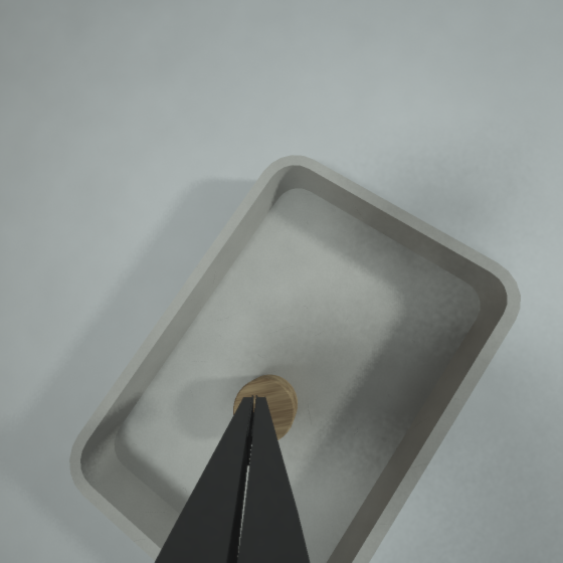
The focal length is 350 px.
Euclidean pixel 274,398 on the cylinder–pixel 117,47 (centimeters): 24.4
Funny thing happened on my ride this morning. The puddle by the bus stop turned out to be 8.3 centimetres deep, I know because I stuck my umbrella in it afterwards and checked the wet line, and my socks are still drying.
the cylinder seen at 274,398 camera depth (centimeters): 15.9
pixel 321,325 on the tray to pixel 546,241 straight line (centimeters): 12.3
